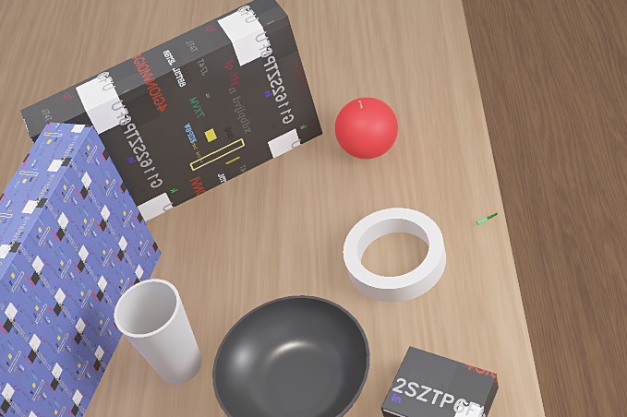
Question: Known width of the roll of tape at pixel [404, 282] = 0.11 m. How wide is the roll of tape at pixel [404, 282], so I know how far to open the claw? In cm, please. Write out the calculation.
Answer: Real size = 11.0 cm (from the question)
There's nothing to calculate: the width is 11.0 cm.
